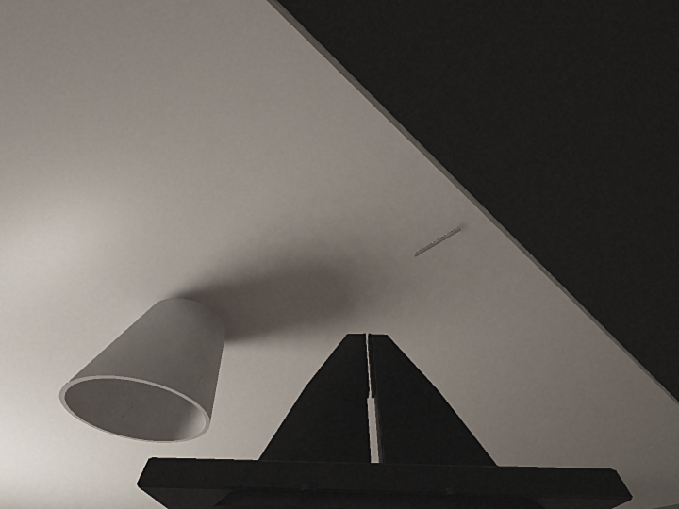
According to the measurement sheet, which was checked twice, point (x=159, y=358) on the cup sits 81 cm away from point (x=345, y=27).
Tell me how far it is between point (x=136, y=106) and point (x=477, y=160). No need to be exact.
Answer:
Straight line: 93 cm.
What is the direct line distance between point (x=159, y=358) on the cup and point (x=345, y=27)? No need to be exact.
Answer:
Straight line: 81 cm.
